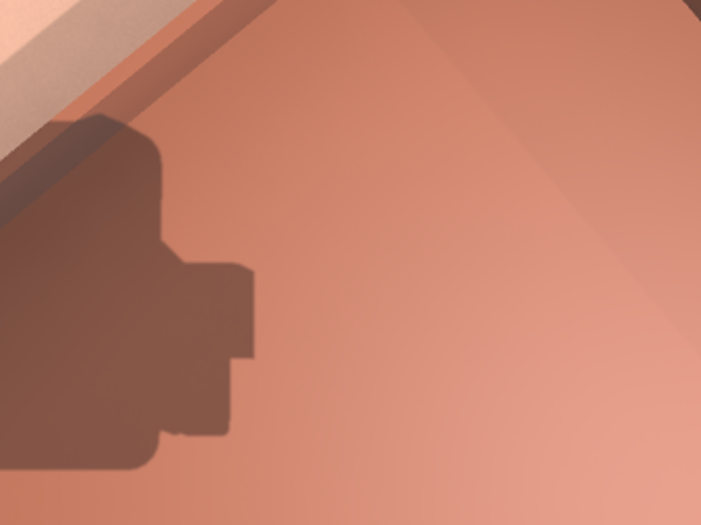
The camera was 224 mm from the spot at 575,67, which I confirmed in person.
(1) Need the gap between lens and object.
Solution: 224 mm
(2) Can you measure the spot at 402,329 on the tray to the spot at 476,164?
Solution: 40 mm
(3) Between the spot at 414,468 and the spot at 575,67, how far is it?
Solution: 96 mm
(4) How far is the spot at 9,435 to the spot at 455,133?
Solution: 117 mm
